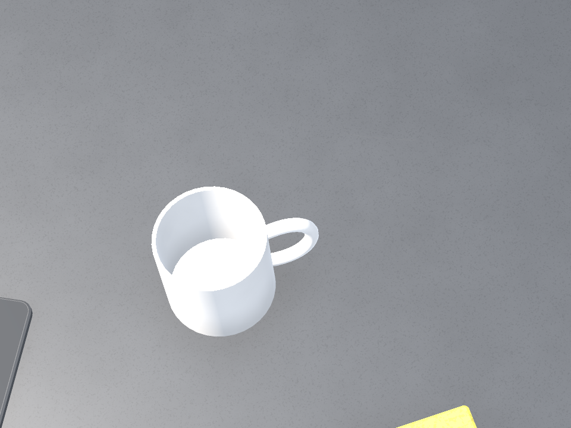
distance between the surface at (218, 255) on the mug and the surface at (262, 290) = 0.067m
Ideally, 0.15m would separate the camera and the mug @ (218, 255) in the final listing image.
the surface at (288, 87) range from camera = 1.264m
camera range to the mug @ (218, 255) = 1.199m
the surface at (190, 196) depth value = 1.137m
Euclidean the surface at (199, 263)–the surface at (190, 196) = 0.078m
